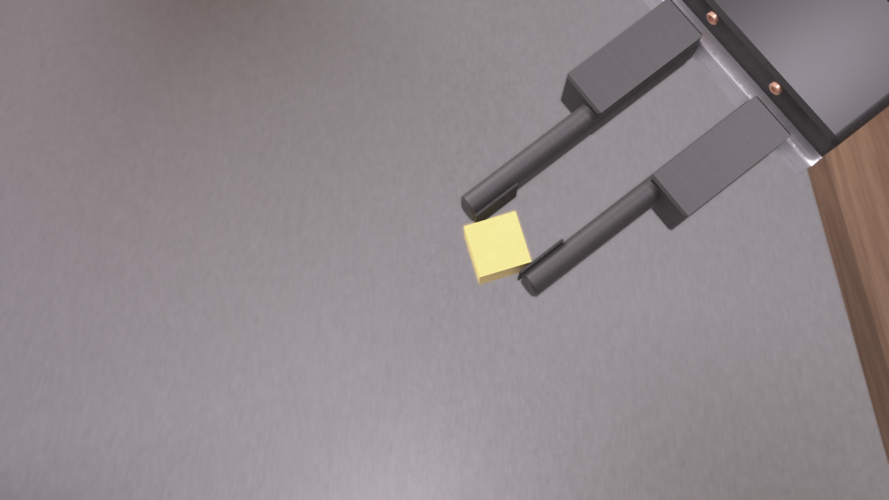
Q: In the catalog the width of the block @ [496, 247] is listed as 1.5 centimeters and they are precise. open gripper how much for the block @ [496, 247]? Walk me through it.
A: True size ≈ 1.5 cm (your figure)
There's nothing to calculate: the width is 1.5 cm.
